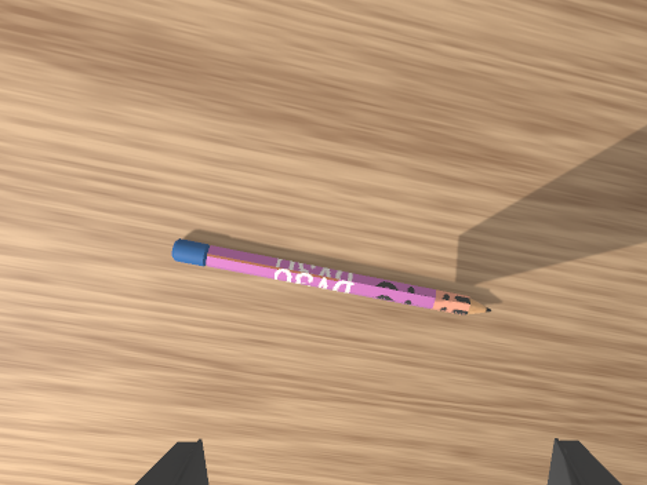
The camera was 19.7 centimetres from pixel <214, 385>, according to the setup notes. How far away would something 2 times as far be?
39.4 centimetres
